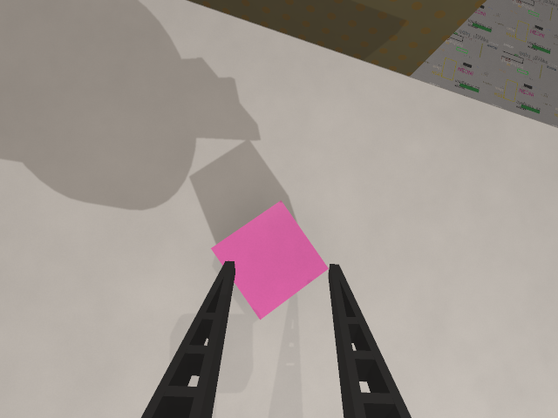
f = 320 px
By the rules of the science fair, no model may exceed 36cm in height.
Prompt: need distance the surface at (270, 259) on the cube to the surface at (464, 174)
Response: Straight line: 17cm.

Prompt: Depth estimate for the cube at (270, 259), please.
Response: The cube at (270, 259) sits about 17cm away.

